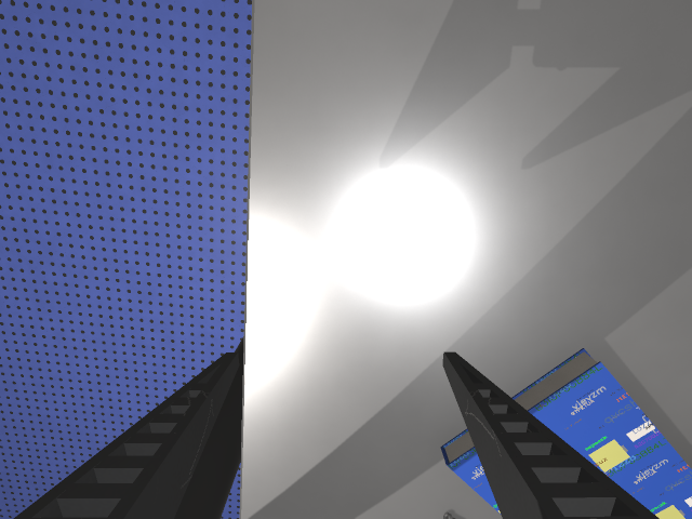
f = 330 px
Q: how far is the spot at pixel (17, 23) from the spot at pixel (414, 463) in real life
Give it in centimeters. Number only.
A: 127.9
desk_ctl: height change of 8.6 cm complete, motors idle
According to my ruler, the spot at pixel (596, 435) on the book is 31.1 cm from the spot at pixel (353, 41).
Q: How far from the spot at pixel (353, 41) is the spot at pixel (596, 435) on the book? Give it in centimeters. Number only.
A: 31.1
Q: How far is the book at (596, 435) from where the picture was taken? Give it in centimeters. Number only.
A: 24.1
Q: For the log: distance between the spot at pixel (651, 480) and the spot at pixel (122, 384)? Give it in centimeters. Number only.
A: 135.6
